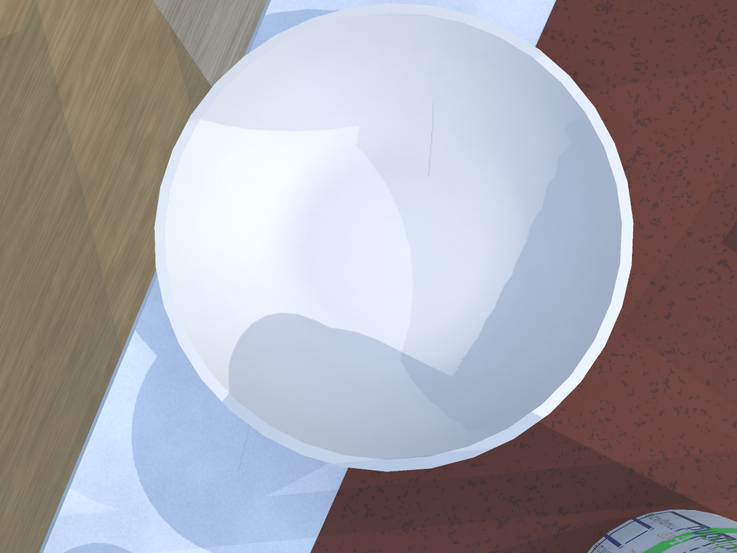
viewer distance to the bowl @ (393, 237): 23.4 centimeters.
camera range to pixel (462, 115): 23.1 centimeters.
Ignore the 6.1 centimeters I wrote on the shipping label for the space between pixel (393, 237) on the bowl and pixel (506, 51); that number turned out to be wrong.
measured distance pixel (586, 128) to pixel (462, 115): 4.1 centimeters.
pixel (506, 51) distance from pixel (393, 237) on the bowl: 6.4 centimeters.
